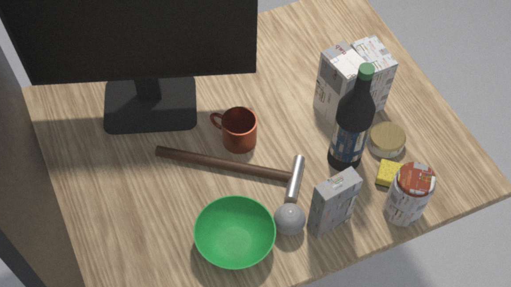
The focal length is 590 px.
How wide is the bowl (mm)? The true width of the bowl is 162 millimeters.
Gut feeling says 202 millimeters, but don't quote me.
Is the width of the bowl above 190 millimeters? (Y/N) N
